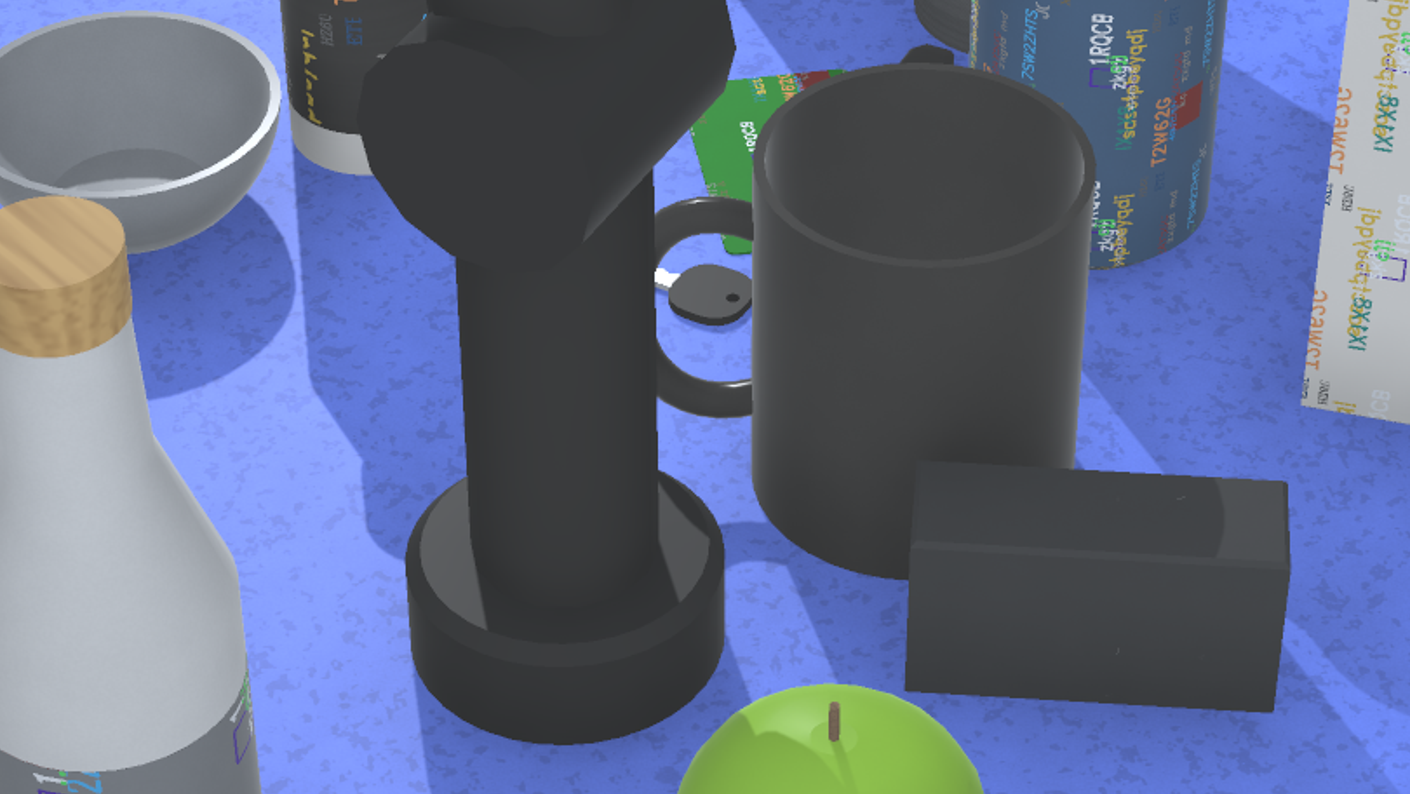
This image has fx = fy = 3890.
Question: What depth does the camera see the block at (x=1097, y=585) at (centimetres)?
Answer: approx. 96.7cm

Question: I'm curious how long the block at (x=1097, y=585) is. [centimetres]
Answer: approx. 9.4cm

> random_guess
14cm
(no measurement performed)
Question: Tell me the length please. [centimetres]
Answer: approx. 9.4cm

